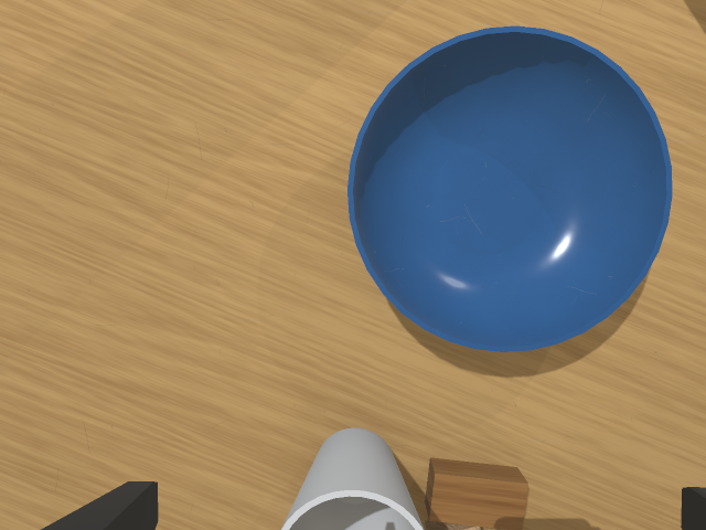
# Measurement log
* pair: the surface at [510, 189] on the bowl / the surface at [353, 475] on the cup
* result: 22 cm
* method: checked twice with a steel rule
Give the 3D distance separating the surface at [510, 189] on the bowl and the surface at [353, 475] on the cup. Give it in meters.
I get 0.22 m.

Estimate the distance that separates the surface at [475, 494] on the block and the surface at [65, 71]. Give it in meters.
Straight line: 0.427 m.

